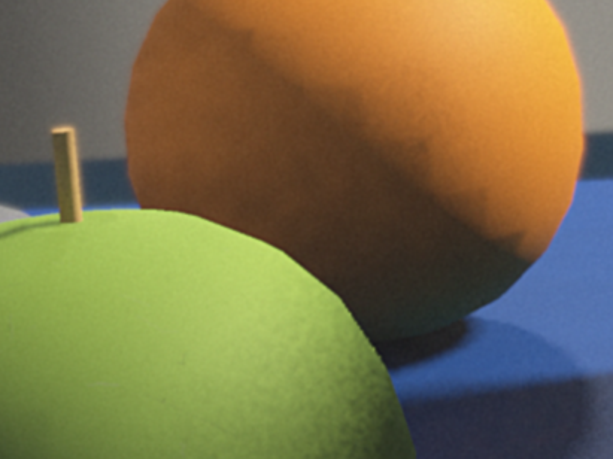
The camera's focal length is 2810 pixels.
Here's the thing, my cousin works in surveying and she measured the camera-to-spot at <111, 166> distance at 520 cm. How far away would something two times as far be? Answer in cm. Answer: 1040 cm
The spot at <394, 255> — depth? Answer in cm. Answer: 51.3 cm
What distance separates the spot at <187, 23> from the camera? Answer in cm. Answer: 52.4 cm
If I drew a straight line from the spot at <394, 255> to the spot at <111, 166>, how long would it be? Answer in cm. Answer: 470.3 cm
